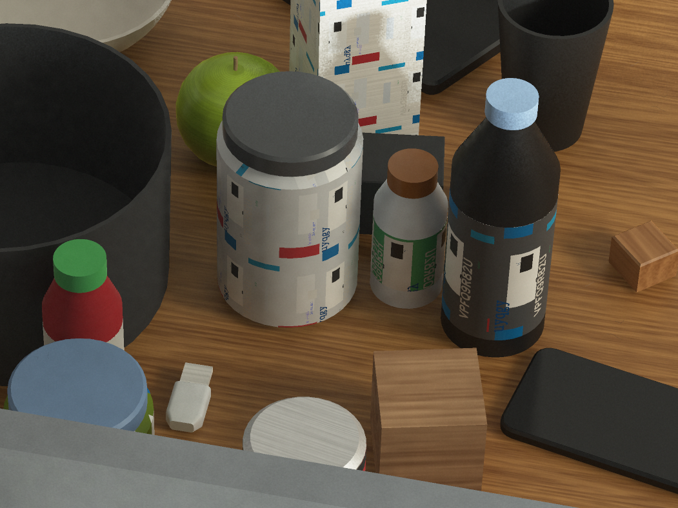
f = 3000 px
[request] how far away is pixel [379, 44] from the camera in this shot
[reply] approx. 6.1 ft
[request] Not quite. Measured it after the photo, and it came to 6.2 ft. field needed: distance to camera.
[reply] 6.2 ft
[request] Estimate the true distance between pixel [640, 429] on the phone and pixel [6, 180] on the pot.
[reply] approx. 1.5 ft
